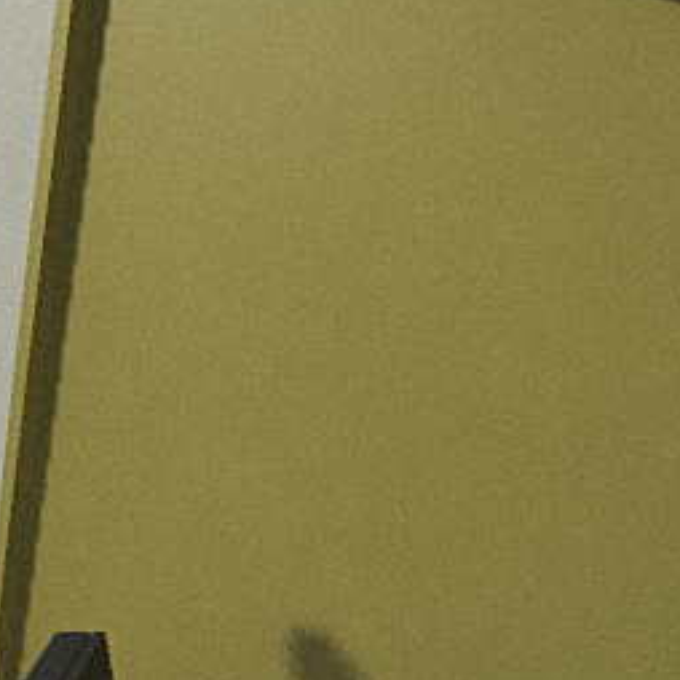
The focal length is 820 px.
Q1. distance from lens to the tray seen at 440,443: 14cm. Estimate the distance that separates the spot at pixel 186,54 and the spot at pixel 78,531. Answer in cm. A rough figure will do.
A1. 8cm

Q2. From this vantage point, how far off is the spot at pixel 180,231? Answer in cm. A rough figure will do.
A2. 14cm

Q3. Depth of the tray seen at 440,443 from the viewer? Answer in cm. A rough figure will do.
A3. 14cm

